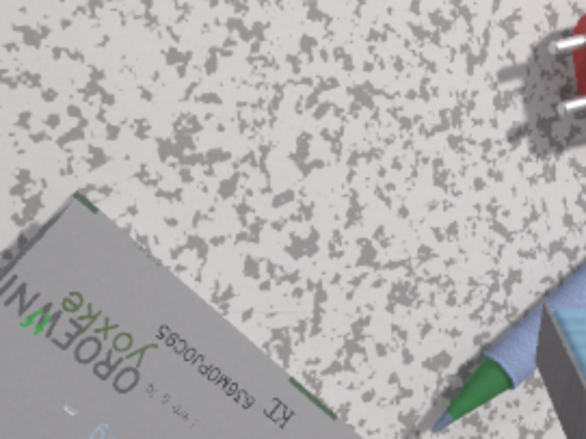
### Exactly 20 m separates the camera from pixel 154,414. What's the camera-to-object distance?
About 20.3cm, going by the photo. Is 20 m a typo?

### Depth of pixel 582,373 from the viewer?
about 9.9cm

